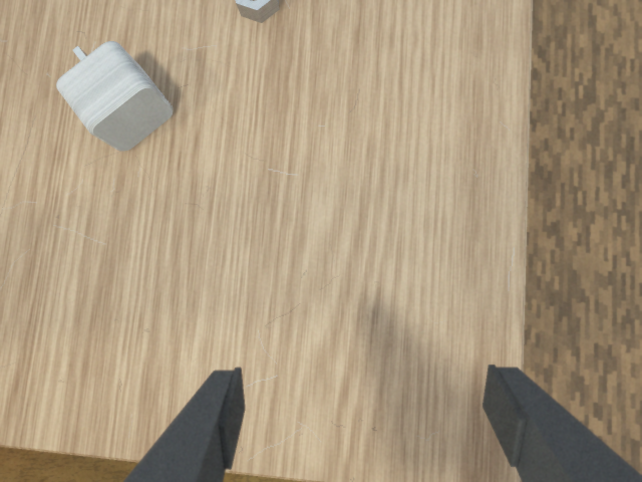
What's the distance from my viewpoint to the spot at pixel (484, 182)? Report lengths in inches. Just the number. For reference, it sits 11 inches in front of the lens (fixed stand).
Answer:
11
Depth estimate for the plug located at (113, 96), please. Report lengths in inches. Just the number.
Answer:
10.1
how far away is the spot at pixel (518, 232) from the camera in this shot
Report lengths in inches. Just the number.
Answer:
10.8
